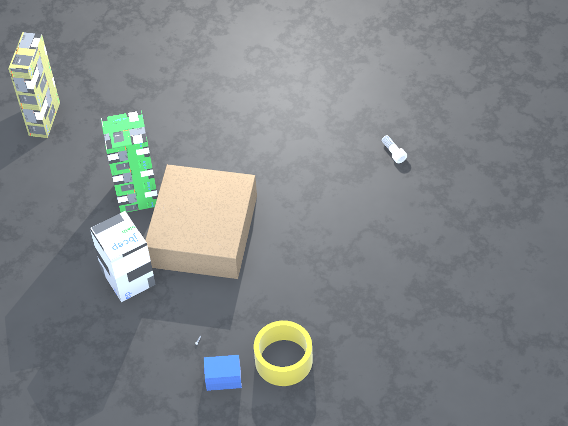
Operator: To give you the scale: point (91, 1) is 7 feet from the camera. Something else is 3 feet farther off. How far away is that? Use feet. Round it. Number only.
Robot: 10
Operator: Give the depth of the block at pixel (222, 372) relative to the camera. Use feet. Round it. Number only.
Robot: 6
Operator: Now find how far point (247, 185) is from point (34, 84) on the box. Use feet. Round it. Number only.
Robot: 1
